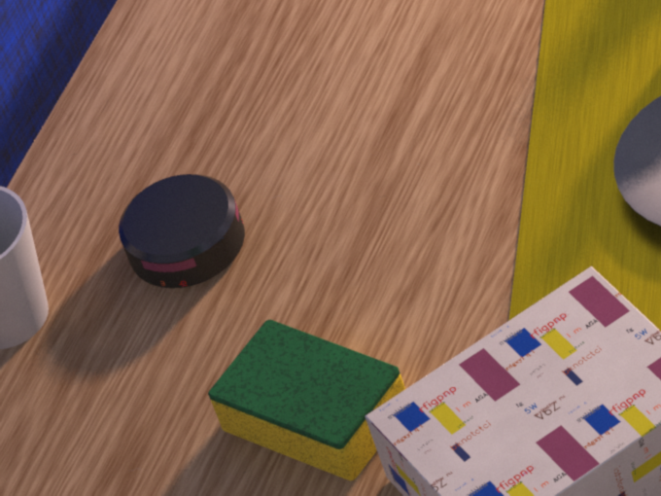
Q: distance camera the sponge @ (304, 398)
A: ~2.19m
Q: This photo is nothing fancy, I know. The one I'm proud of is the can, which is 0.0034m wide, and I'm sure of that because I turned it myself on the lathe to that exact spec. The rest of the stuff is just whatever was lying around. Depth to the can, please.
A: ~2.33m
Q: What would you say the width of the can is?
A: That 0.0034m doesn't fit this picture. I'd estimate 0.08m.
